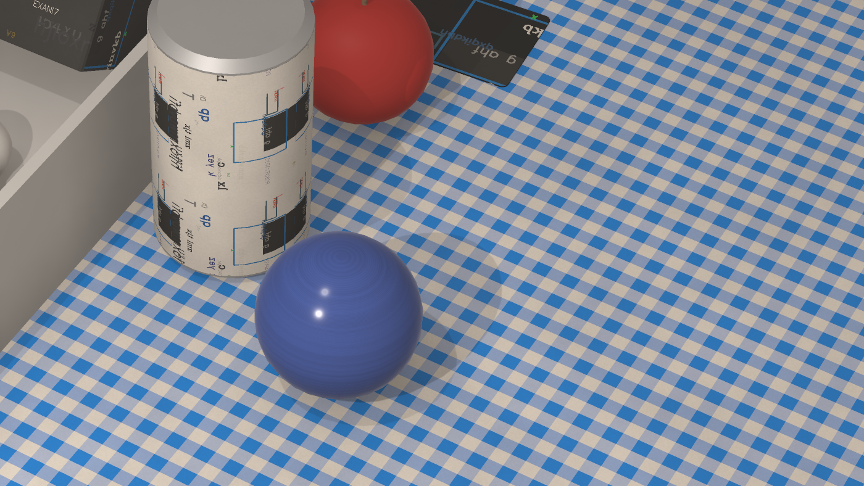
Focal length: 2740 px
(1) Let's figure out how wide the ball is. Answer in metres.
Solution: Looks like 0.07 m.
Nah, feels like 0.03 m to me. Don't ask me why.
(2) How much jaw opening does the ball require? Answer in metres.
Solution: Around 0.07 m across.
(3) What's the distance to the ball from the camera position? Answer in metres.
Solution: Maybe 1.05 m.
